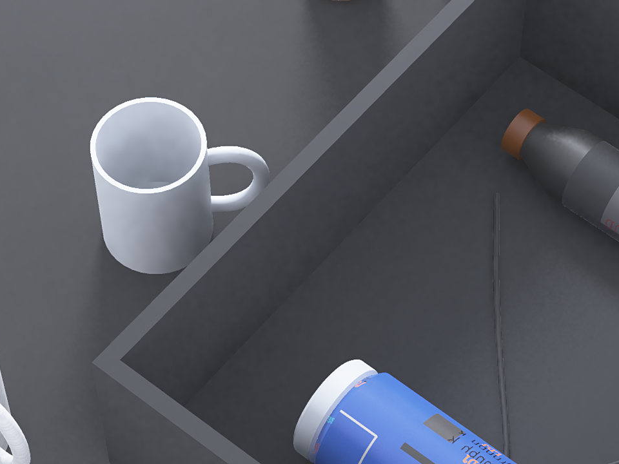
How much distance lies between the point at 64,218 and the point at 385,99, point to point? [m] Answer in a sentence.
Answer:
Between the point at 64,218 and the point at 385,99, the distance is 0.23 metres.
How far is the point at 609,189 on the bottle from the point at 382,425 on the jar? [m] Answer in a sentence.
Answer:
A straight line from the point at 609,189 on the bottle to the point at 382,425 on the jar would be 0.23 metres long.
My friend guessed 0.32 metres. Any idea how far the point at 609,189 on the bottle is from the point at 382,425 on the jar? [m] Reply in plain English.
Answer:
Straight-line distance, the point at 609,189 on the bottle to the point at 382,425 on the jar: 0.23 metres.
